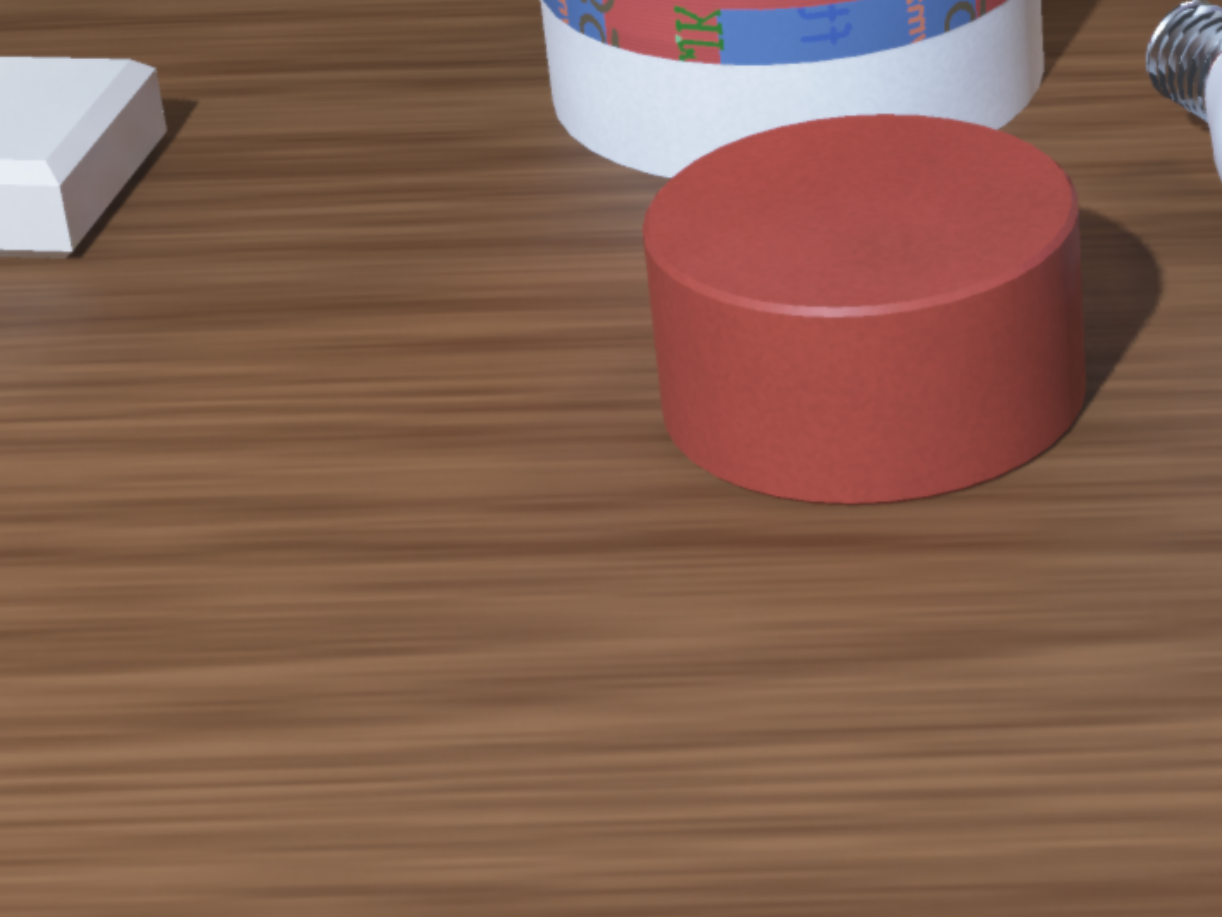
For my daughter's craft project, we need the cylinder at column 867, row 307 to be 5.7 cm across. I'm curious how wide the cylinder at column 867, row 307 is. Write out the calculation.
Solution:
Distance ≈ 35.6 cm
Edges: (652, 319), (1081, 299)
Span in pixels = sqrt((1081 - 652)^2 + (319 - 299)^2) = 429 px
Focal length ≈ 3680 px
True span = distance * span in pixels / focal length = 35.6 * 429 / 3680 = 4.2 cm
